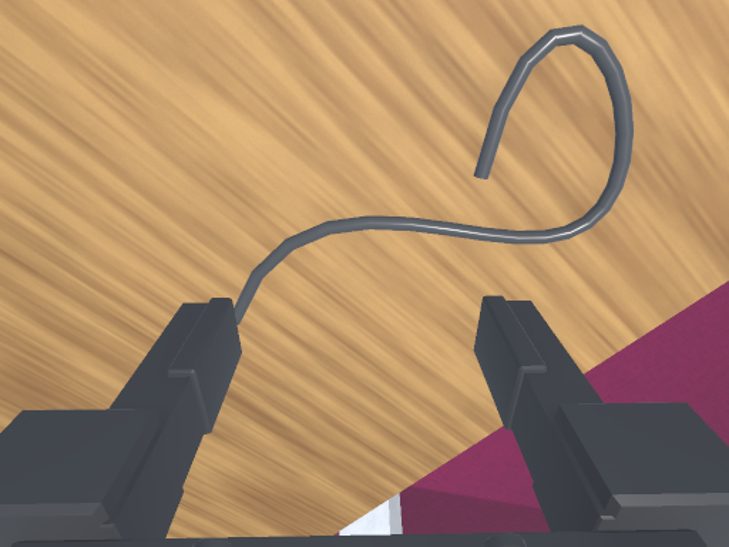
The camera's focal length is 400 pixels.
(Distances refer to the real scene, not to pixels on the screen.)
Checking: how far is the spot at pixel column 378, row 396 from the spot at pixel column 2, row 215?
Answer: about 21.7 centimetres
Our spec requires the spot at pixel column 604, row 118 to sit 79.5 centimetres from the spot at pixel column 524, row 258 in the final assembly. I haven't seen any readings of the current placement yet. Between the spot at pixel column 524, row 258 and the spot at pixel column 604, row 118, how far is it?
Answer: about 6.9 centimetres
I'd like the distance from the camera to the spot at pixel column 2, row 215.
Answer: about 19.2 centimetres
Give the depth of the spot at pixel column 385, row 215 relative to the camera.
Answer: about 19 centimetres
